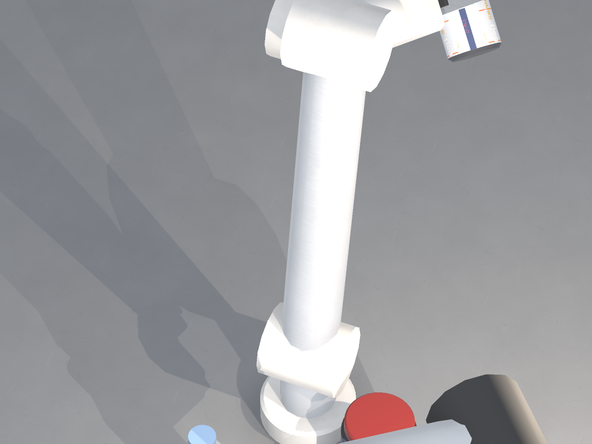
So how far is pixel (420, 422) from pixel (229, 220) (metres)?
about 0.38 metres
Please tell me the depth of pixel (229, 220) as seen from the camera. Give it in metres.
about 2.77 metres
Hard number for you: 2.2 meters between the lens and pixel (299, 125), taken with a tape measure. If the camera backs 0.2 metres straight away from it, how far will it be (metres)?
2.4 metres
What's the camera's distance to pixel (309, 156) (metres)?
about 2.2 metres
